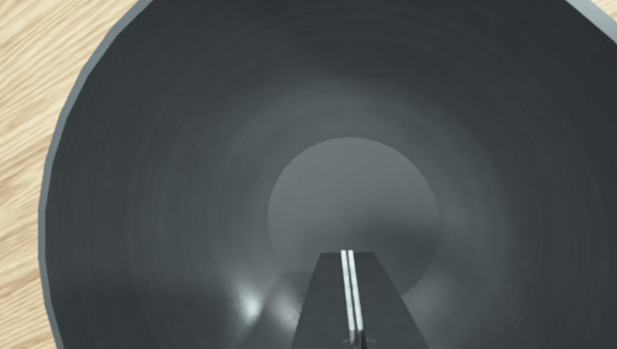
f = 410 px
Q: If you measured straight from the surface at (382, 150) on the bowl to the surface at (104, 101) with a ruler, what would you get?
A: About 104 millimetres.
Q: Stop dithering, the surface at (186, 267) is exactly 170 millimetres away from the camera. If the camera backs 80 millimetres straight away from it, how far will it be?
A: 250 millimetres.
